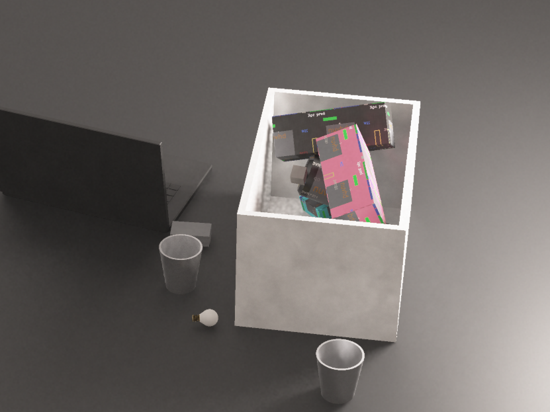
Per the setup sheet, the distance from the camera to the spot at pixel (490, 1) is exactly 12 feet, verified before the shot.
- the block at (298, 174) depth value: 9 feet
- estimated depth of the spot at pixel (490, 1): 12 feet
